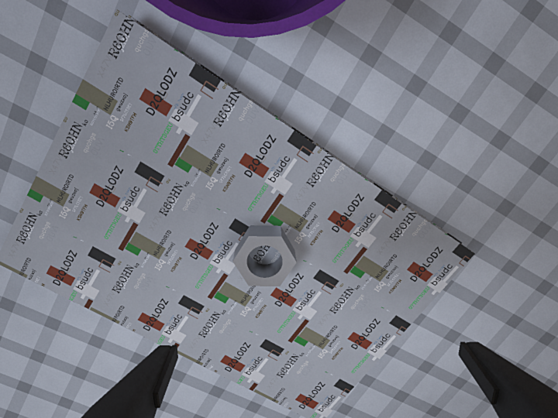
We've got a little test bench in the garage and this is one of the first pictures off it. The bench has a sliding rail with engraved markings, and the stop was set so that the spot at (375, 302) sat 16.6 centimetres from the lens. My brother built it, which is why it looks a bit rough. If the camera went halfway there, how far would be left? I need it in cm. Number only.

8.3

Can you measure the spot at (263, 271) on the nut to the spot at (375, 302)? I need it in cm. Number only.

5.3

